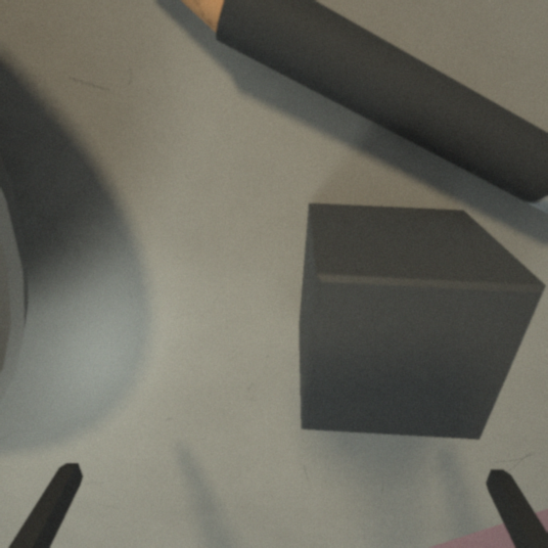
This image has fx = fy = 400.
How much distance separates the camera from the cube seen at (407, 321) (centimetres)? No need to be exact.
It's about 8 centimetres away.
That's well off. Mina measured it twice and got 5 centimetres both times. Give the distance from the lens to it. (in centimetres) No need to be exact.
The camera is 5 centimetres from the cube seen at (407, 321).
